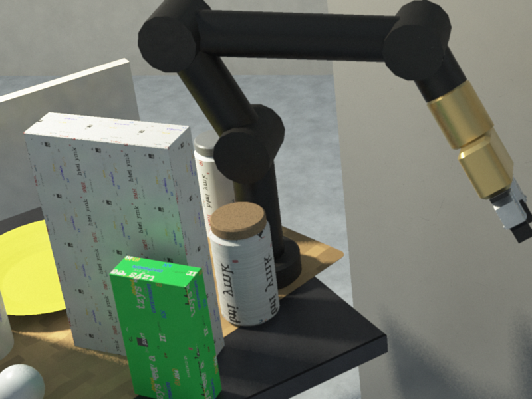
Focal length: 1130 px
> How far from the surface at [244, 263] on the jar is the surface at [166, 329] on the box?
16 centimetres
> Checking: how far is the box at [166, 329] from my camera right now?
123 centimetres
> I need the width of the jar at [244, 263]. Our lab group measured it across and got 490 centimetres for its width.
I think there's been a mix-up: it looks like 7 centimetres, not 490 centimetres.
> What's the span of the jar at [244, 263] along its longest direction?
15 centimetres
